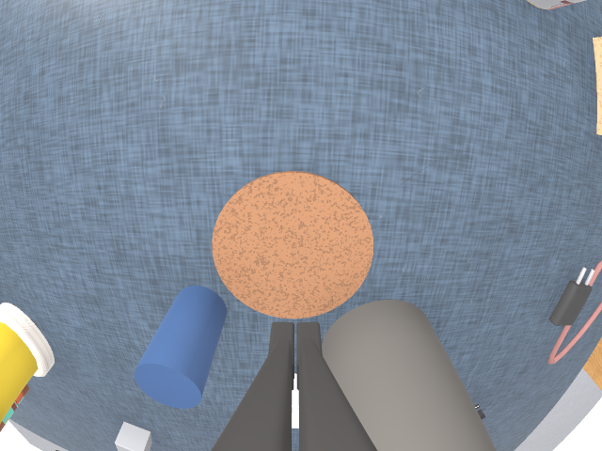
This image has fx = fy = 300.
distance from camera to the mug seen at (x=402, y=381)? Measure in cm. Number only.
12
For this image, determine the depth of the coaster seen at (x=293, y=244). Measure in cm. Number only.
16.3
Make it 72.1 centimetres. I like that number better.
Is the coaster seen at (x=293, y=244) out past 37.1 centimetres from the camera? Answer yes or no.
no
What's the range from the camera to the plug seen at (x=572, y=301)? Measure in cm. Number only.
17.7
